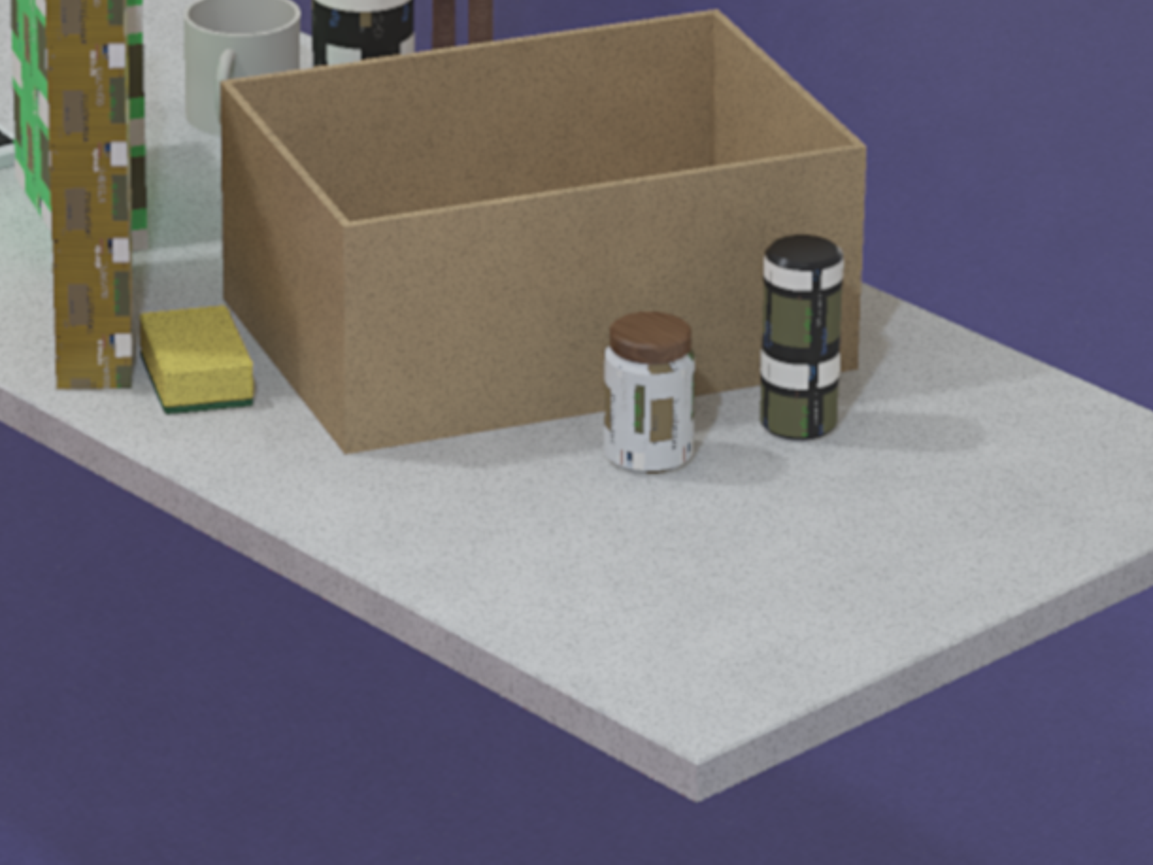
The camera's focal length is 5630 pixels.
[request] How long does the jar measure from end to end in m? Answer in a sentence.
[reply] The overall length of the jar works out to 0.11 m.
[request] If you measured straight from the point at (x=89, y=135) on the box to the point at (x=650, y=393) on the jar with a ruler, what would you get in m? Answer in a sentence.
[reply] In the real scene, the point at (x=89, y=135) on the box and the point at (x=650, y=393) on the jar are separated by 0.42 m, point to point.
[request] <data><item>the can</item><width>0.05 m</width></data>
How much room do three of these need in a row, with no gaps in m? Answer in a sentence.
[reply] Going by the figure you gave, it's 0.15 m.
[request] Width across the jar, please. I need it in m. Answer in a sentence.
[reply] The physical width of the jar comes out to 0.06 m.
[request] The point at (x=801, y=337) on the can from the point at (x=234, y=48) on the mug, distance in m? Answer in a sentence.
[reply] Between the point at (x=801, y=337) on the can and the point at (x=234, y=48) on the mug, the distance is 0.64 m.
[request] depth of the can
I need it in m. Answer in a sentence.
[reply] The can has a depth from the camera of 3.73 m.
